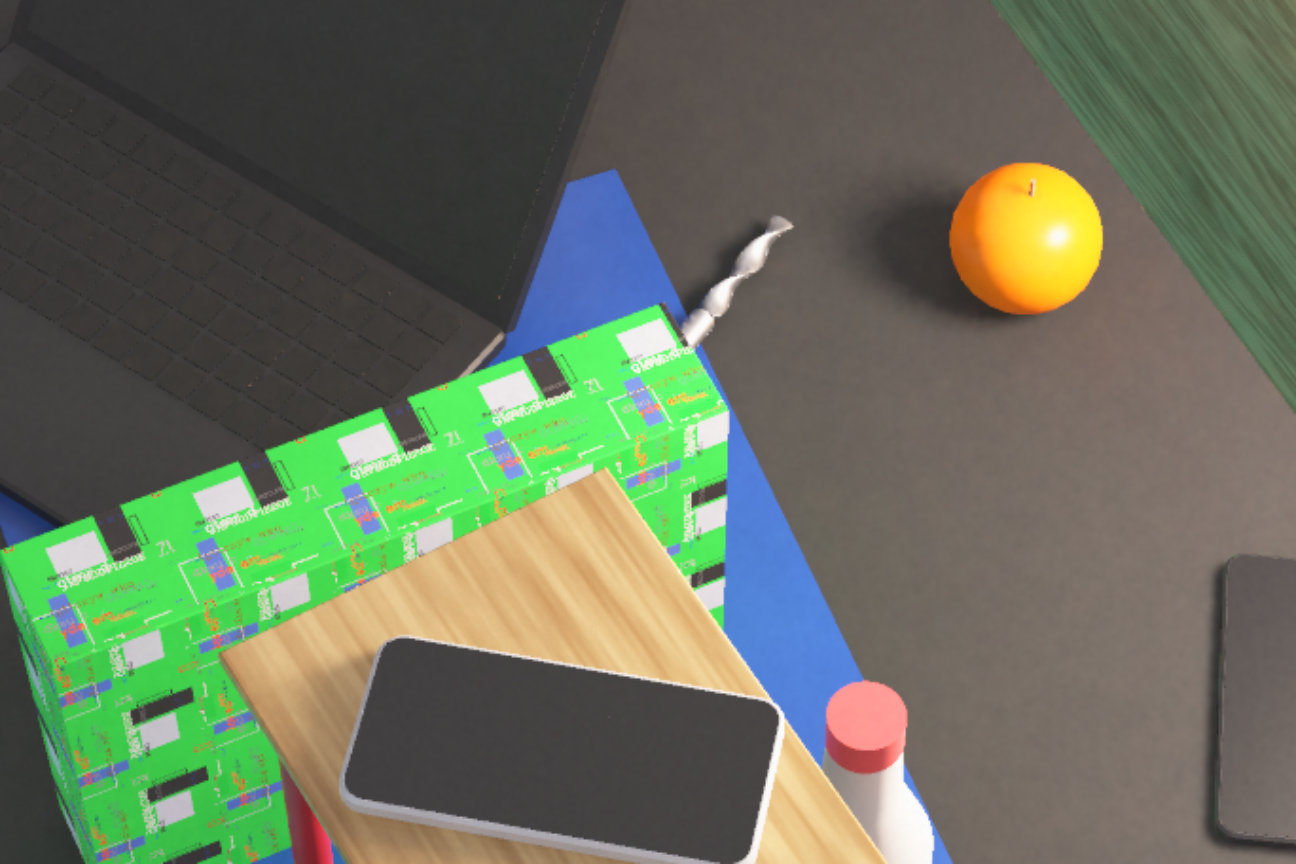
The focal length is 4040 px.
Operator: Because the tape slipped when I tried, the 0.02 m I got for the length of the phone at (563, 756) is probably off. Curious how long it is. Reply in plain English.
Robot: Maybe 0.15 m.
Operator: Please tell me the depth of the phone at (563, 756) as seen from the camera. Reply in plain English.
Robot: Close to 1.42 m.
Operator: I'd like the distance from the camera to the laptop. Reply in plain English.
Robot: Approximately 1.91 m.
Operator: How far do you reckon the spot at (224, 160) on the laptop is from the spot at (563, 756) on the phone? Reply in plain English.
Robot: 0.59 m
